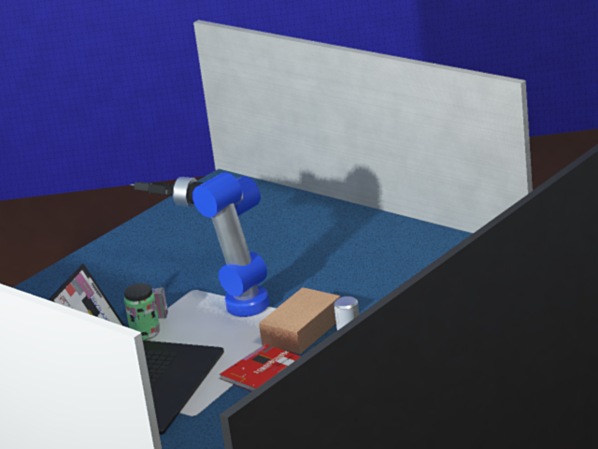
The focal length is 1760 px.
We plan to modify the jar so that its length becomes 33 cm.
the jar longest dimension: 13 cm
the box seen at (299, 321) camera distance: 402 cm
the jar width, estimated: 7 cm
